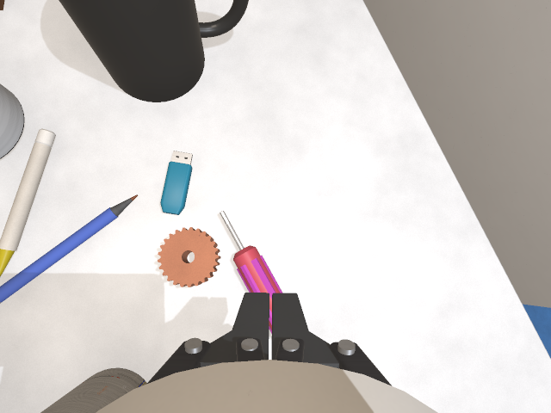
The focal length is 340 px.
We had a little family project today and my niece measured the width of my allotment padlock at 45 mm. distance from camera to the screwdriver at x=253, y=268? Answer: 227 mm
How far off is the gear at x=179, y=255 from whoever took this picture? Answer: 220 mm
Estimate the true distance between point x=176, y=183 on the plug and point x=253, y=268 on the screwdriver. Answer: 83 mm
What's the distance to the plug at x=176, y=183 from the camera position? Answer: 242 mm
